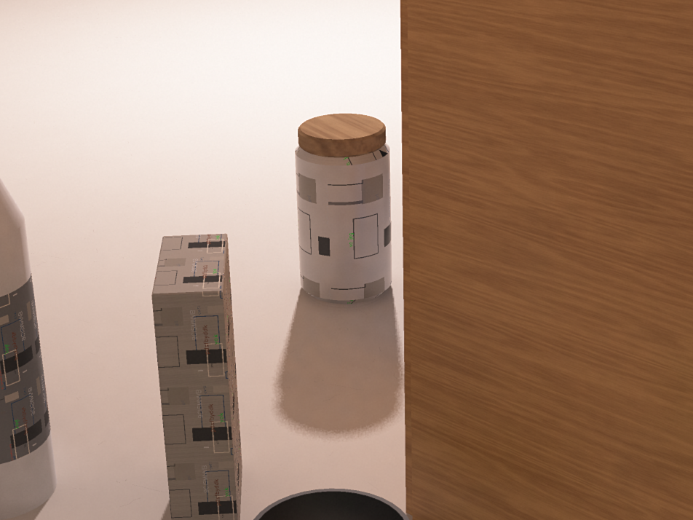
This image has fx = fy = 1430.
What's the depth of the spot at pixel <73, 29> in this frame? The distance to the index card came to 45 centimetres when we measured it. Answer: 203.6 centimetres
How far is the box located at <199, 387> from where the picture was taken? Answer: 82.1 centimetres
